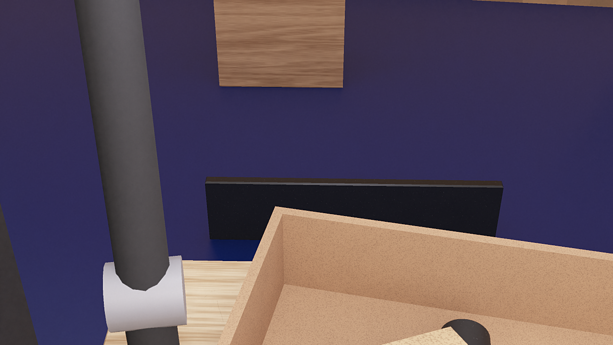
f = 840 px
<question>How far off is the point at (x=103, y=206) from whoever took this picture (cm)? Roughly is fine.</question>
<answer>~257 cm</answer>
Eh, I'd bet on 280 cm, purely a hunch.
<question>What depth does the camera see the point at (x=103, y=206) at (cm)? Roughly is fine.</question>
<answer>~257 cm</answer>
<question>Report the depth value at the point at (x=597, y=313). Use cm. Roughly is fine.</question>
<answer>~101 cm</answer>
